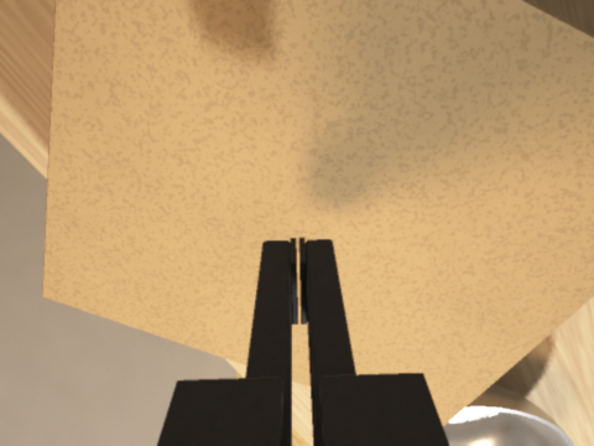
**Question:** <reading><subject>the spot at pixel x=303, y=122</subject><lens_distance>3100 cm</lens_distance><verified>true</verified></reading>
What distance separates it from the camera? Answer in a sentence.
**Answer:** It looks closer to 14 cm, so I'd double-check that 3100 cm.

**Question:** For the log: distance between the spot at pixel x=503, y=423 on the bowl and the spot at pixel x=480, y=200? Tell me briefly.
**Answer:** About 27 cm apart.

